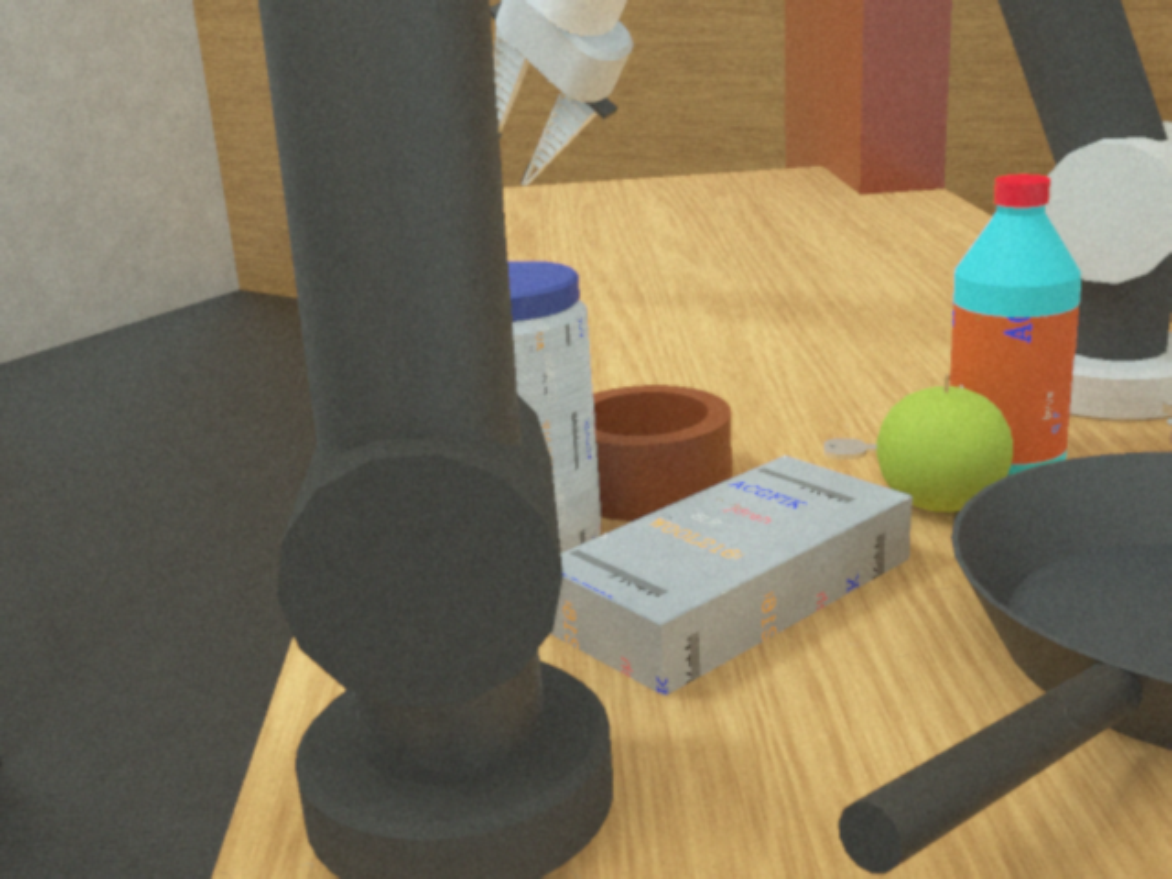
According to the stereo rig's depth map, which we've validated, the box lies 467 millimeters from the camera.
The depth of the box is 467 millimeters.
